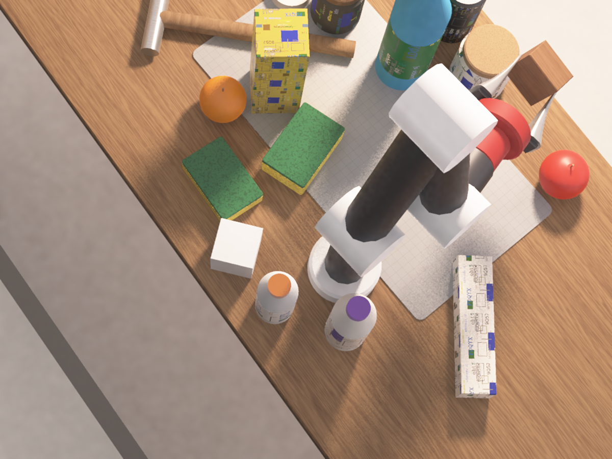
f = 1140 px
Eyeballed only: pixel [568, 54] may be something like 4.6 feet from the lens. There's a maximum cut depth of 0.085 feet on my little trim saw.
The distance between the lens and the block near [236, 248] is 5 feet.
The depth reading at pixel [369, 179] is 4.2 feet.
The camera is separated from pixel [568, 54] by 8.5 feet.
